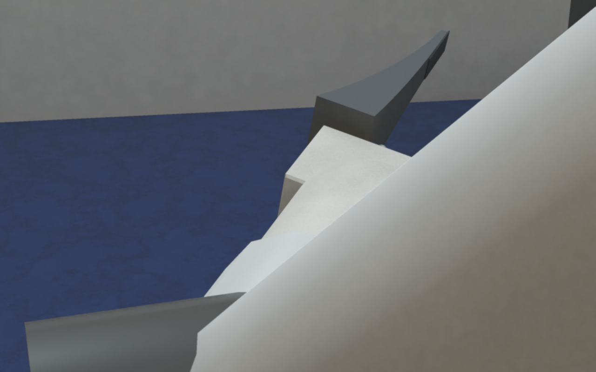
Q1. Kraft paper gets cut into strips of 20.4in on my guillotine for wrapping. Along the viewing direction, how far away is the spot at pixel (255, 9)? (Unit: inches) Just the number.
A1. 121.9

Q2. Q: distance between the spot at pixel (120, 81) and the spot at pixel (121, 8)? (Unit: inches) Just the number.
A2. 8.4

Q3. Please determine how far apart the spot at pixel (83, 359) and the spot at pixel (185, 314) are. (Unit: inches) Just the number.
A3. 1.3

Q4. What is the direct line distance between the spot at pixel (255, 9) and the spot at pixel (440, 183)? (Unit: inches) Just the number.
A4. 114.7

